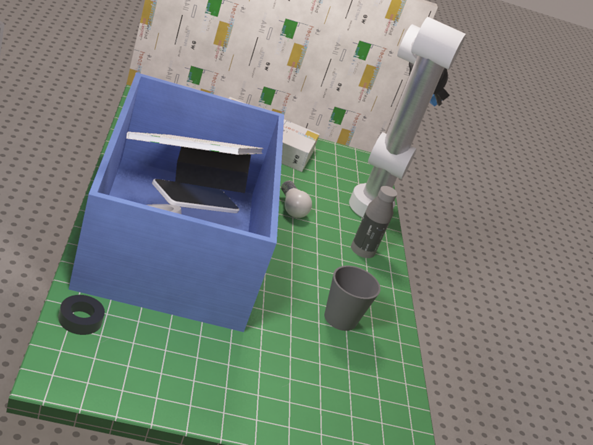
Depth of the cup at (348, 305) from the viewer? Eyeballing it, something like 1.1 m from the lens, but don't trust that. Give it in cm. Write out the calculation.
True size: about 6.8 cm
Opposite edges: (331, 285), (366, 311)
Size in pixels = sqrt((366 - 331)^2 + (311 - 285)^2) = 44 px
Focal length: about 880 px
Distance from the camera = focal length * true size / size in pixels = 880 * 6.8 / 44 = 136.0 cm
